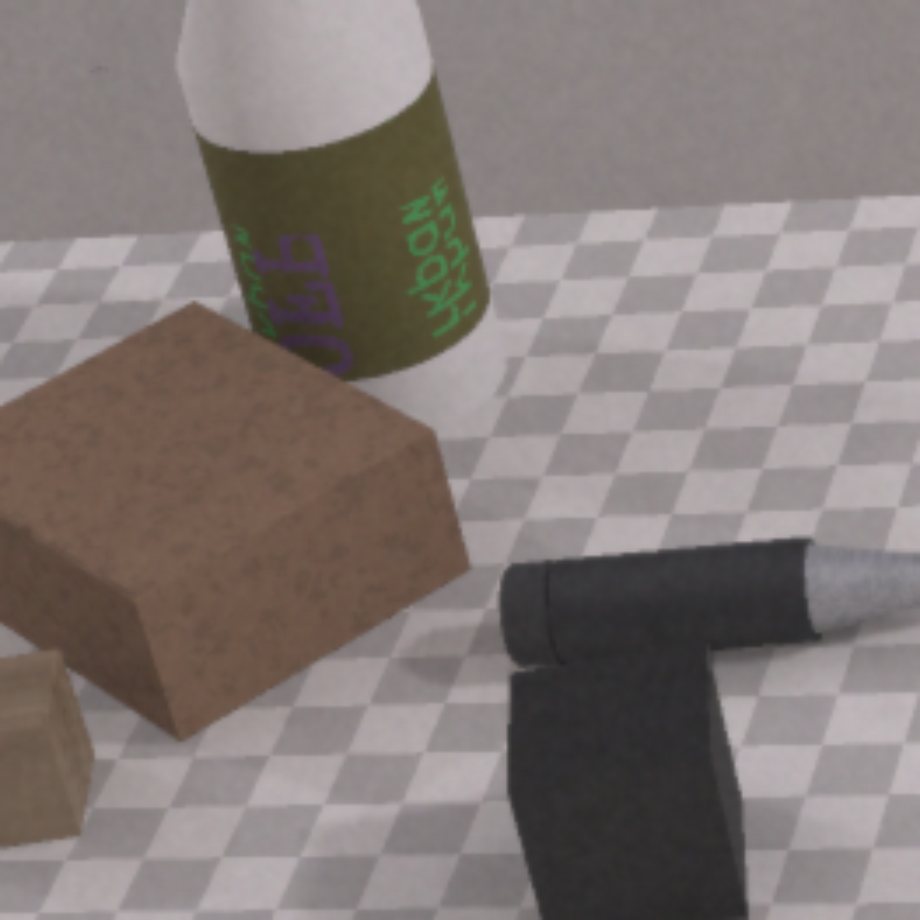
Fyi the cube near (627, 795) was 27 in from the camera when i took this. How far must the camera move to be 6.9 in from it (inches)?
20.1 in

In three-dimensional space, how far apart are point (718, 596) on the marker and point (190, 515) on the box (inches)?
about 3.7 in

